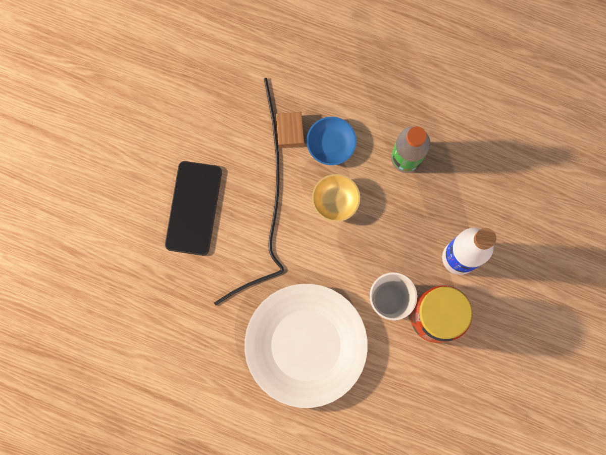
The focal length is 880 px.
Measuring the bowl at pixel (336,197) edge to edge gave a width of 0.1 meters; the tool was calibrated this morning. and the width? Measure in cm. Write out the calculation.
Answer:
True size = 10.0 cm (as stated)
So the width is 10.0 cm.
